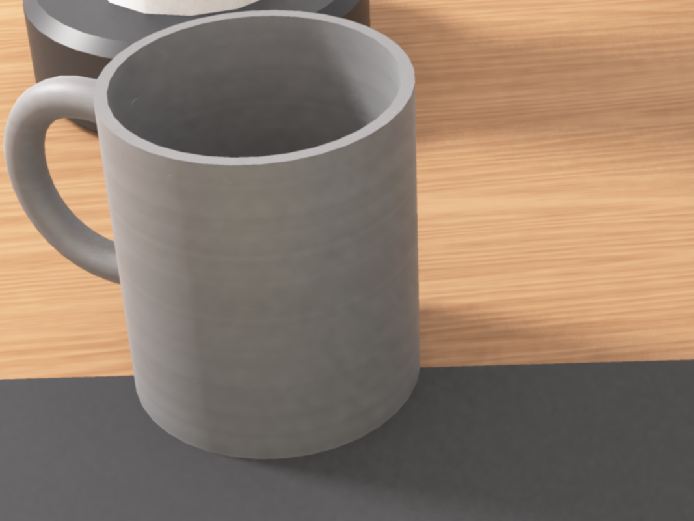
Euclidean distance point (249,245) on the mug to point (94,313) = 10 centimetres
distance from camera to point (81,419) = 38.7 centimetres
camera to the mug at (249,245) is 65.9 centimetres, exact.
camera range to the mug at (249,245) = 65.9 centimetres
